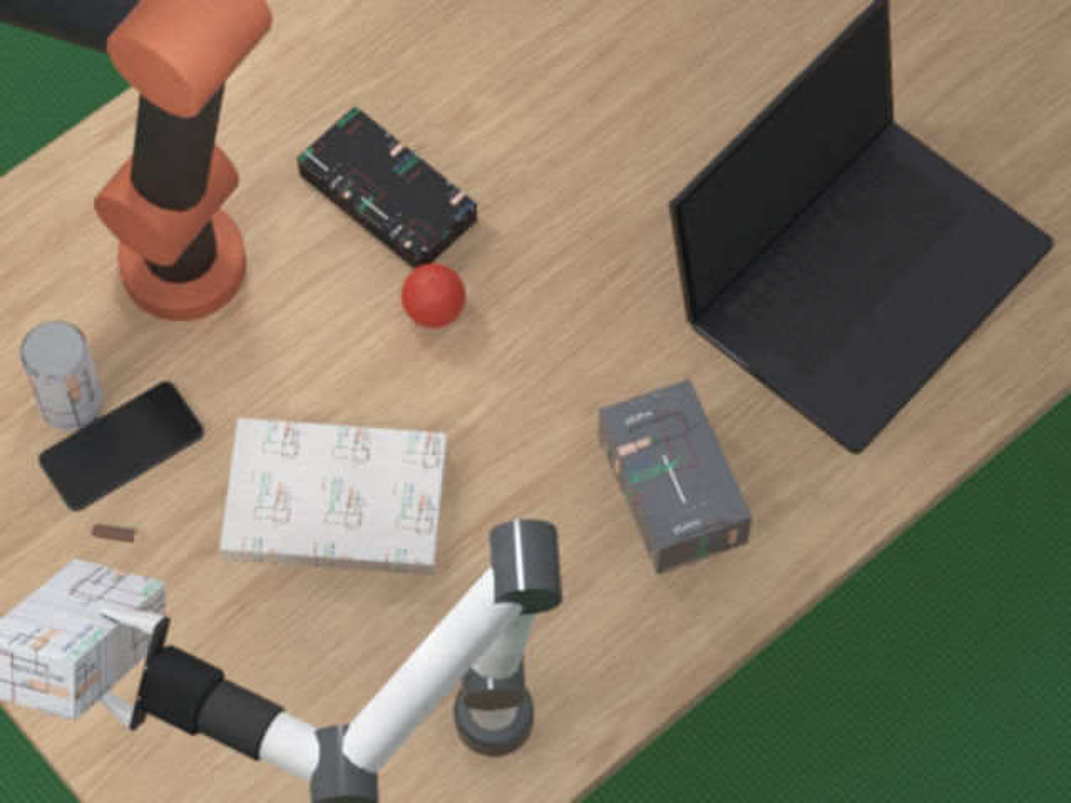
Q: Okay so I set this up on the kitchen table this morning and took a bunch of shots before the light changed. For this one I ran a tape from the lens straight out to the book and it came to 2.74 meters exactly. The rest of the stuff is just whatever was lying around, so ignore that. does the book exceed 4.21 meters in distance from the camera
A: Nope
